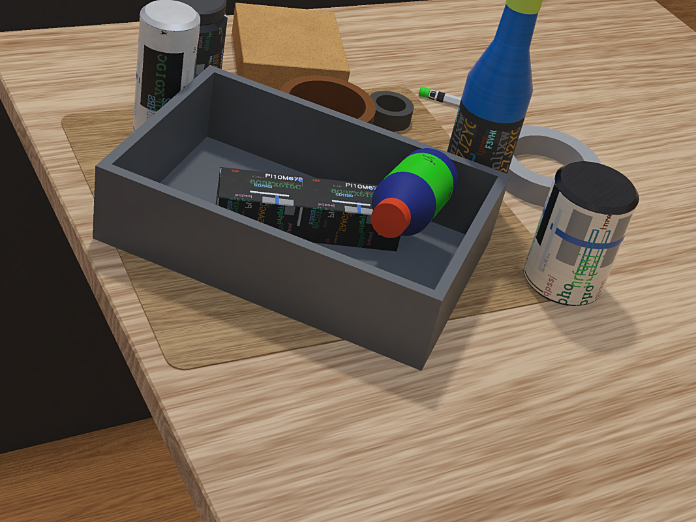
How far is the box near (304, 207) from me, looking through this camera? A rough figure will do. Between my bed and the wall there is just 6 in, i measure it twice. 39 in
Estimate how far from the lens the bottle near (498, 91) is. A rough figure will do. 39 in
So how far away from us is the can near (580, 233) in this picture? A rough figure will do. 38 in
